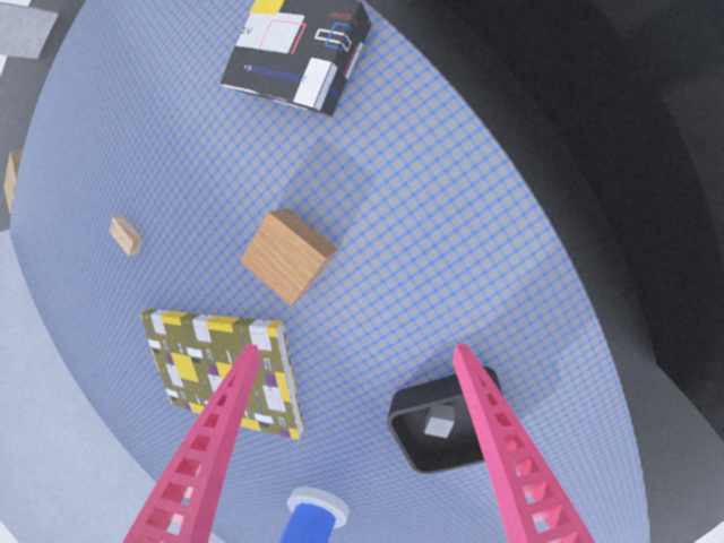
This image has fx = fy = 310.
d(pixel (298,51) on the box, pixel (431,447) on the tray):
376 millimetres
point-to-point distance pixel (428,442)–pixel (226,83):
379 millimetres
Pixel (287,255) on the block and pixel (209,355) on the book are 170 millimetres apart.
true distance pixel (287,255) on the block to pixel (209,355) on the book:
170 millimetres
